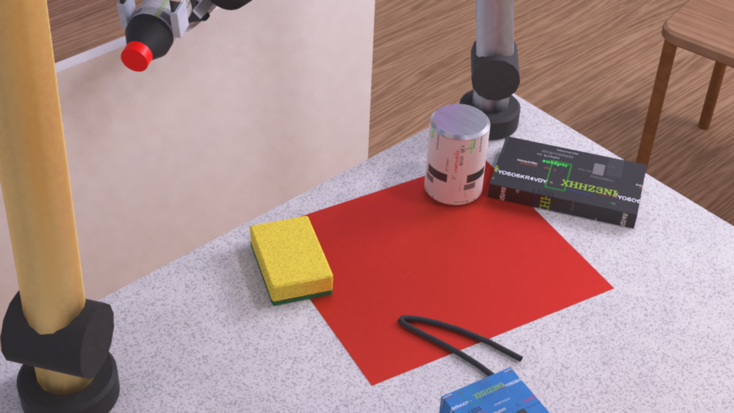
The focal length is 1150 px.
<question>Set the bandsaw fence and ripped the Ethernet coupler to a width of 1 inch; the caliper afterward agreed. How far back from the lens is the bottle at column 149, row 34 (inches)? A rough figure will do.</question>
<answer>Maybe 47 inches.</answer>
